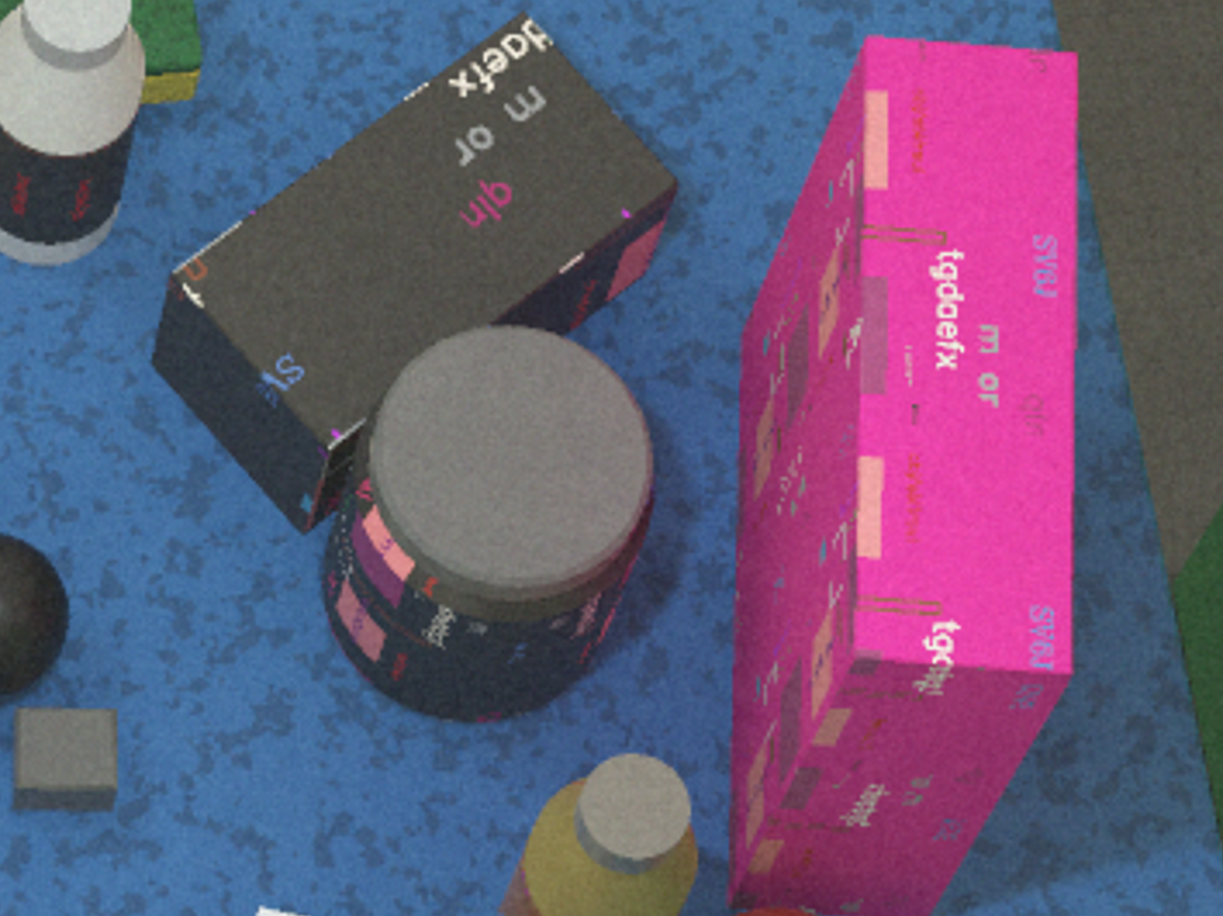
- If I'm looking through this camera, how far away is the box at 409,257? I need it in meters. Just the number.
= 2.05
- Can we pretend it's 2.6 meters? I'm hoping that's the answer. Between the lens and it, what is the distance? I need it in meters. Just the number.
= 2.05
